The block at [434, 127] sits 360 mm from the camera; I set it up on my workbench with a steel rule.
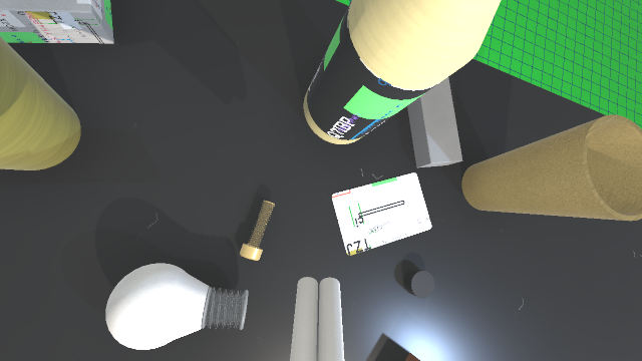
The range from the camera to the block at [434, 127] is 360 mm.
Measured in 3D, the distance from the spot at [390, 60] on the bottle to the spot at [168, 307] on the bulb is 246 mm.
